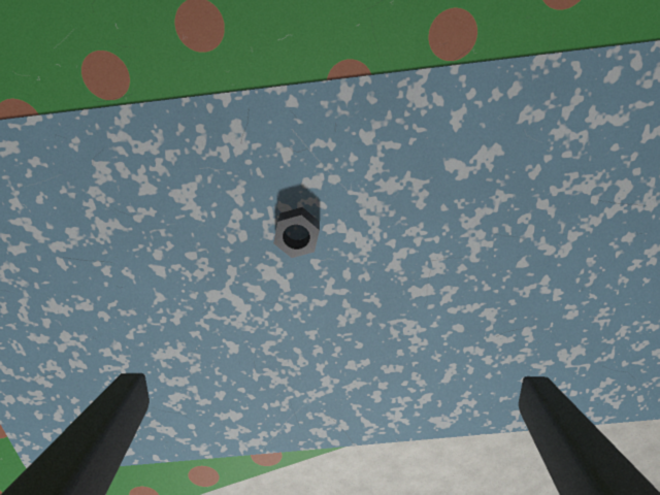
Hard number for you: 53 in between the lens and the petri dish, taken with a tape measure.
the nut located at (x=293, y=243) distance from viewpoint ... 11.9 in
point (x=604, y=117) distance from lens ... 10.9 in
